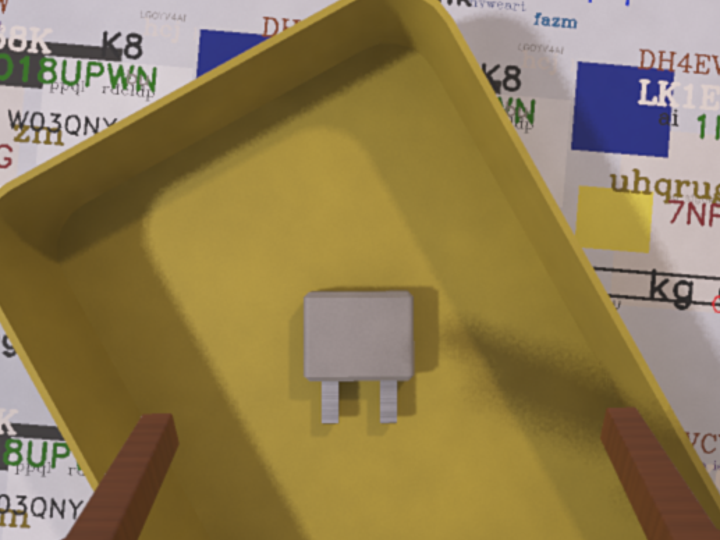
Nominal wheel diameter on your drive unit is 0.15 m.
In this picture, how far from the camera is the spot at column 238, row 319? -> 0.224 m
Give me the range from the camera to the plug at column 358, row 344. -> 0.209 m
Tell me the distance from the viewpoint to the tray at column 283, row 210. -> 0.223 m
